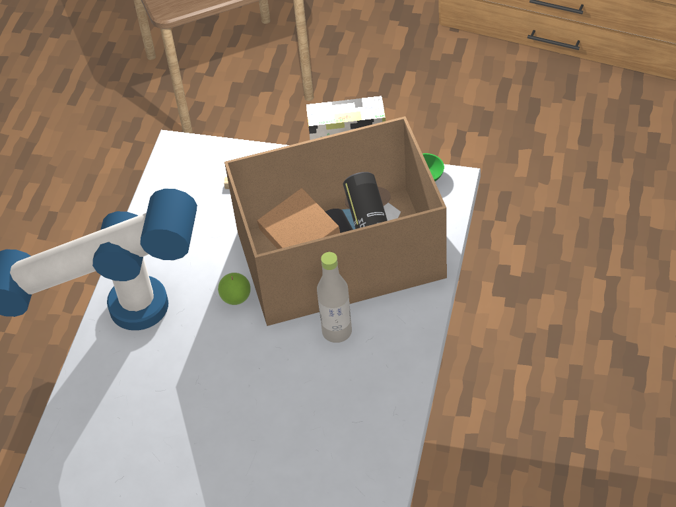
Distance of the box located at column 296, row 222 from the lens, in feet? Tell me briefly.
Somewhere near 8.9 feet.
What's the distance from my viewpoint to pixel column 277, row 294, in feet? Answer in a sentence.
That's 8.7 feet.
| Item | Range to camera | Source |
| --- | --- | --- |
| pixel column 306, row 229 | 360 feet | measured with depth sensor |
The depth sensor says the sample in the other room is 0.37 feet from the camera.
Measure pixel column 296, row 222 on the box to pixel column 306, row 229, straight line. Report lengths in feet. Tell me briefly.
~0.1 feet
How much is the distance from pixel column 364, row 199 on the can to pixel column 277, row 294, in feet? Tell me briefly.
Estimated: 0.8 feet.
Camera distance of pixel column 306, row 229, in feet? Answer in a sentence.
I think there's been a mix-up: it looks like 8.8 feet, not 360 feet.
